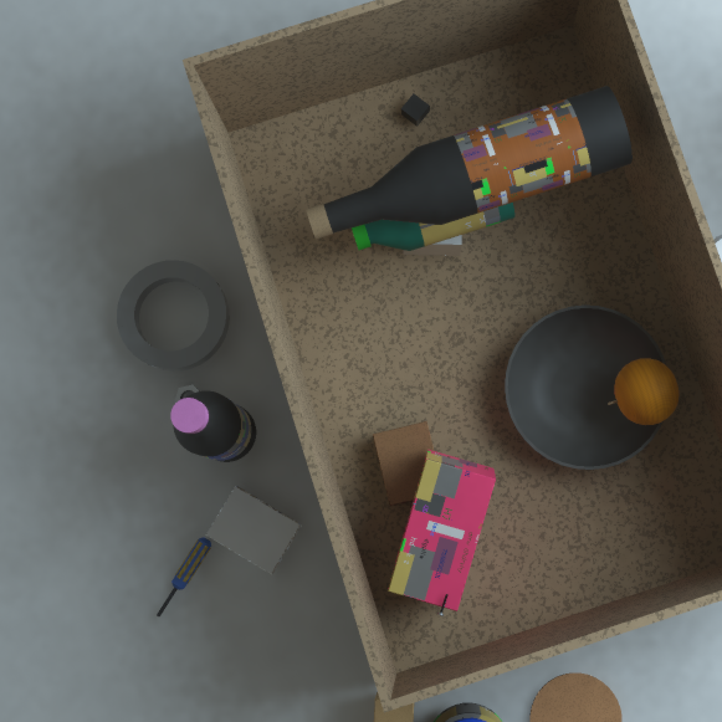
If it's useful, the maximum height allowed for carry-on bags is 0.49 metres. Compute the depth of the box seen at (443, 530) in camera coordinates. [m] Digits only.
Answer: 1.3
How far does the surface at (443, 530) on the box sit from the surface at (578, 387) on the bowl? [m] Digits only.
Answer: 0.22
